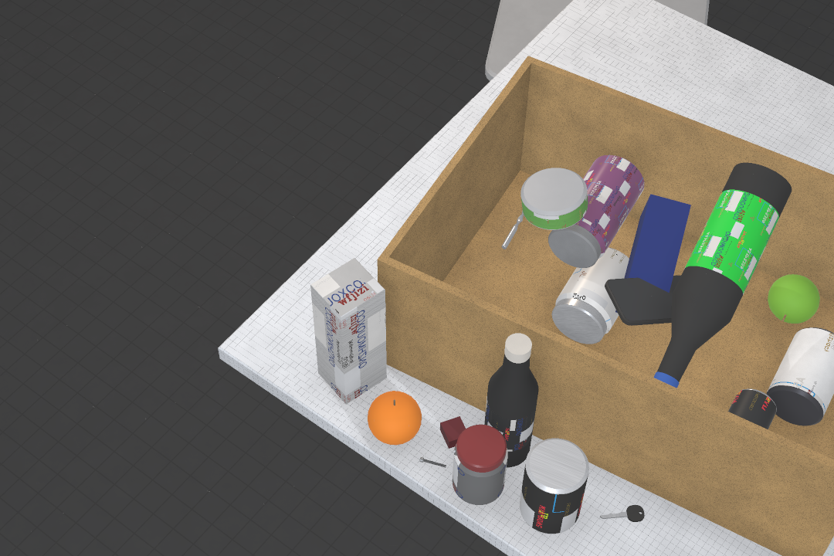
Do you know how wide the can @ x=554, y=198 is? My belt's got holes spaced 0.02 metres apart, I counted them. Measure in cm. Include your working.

Depth ≈ 175.1 cm
Endpoints: (521, 198), (587, 198)
Span in the image = 587 - 521 = 66 px
Focal length ≈ 1370 px
Physical span = depth * span in the image / focal length = 175.1 * 66 / 1370 = 8.4 cm
